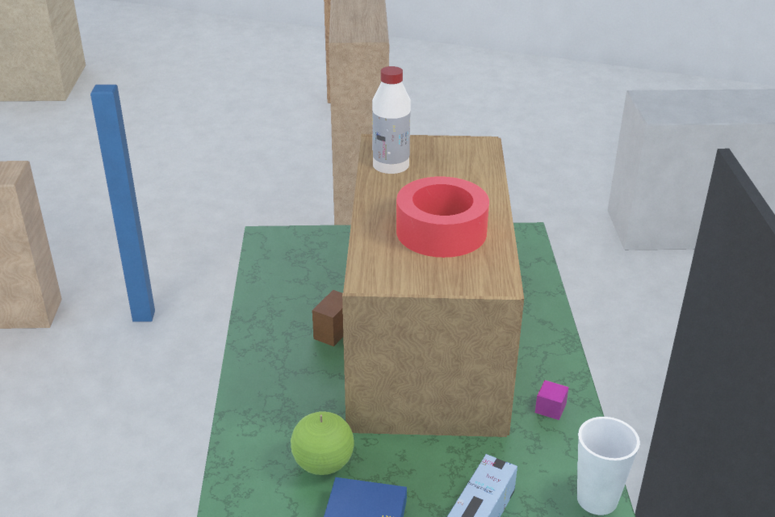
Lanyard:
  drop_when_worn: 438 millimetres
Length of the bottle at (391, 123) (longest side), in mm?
149
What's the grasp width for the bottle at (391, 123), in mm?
49
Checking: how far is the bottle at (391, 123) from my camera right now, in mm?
1297
